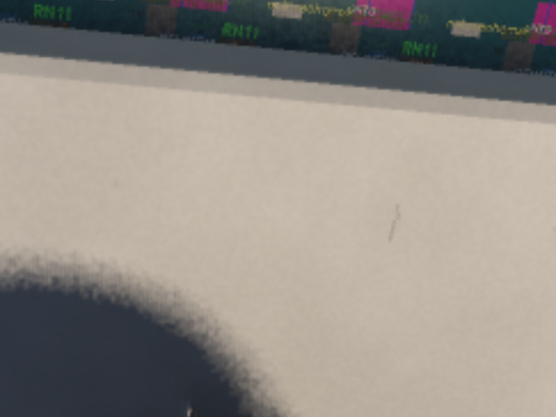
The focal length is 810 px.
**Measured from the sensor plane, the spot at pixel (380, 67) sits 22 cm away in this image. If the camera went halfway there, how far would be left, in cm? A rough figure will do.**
11 cm

